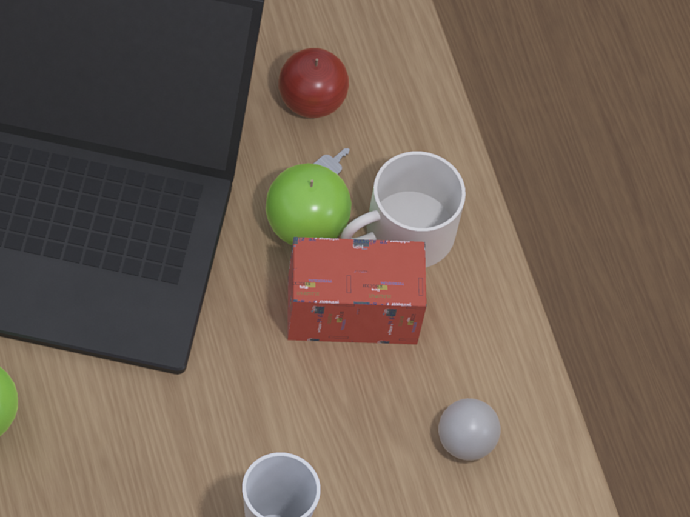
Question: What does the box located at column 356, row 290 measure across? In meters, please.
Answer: 0.13m or so.

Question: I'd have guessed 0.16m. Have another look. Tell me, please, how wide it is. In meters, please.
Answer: Probably around 0.13m.

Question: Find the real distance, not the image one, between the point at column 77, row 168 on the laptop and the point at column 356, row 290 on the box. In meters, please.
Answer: Estimated: 0.31m.

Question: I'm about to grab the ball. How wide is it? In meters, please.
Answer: Just about 0.06m.

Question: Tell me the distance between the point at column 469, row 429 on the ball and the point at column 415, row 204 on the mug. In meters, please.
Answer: Around 0.27m, point to point.

